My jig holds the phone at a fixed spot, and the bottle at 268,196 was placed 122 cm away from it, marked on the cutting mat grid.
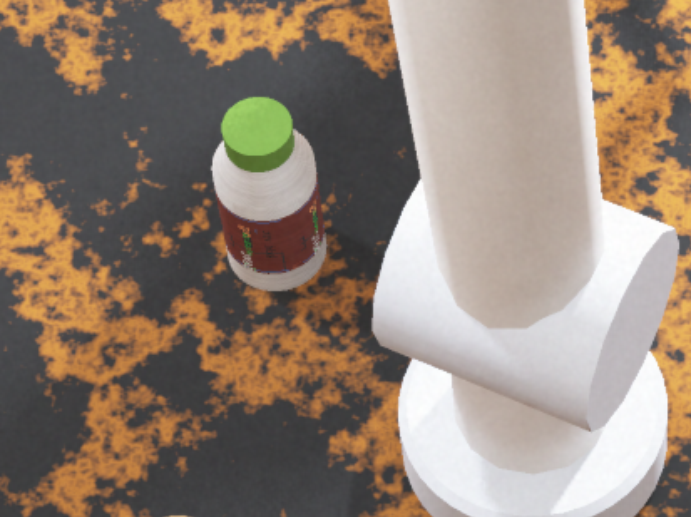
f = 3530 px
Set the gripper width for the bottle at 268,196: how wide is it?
3 cm.
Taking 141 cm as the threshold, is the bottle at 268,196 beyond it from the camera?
No.
